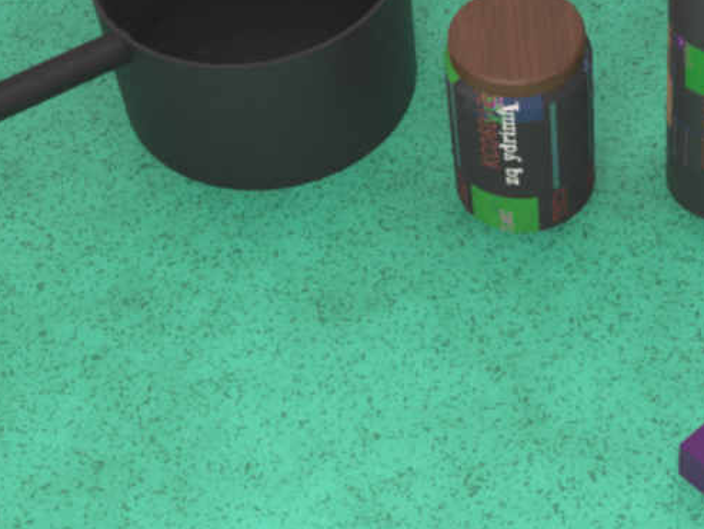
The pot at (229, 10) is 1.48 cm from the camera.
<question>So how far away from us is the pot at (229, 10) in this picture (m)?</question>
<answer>Roughly 1.48 metres. The 1.48 cm figure must have the wrong number or unit.</answer>
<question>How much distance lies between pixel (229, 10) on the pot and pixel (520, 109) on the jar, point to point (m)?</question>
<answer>~0.31 metres.</answer>
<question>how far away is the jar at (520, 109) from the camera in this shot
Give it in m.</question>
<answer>~1.24 metres.</answer>
